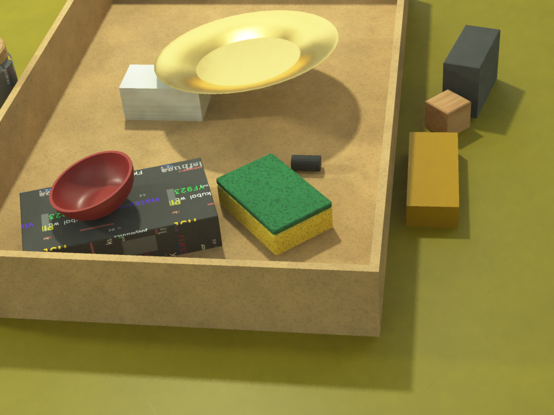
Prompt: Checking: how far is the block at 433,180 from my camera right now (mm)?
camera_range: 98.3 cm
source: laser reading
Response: It's 983 millimeters, as stated.

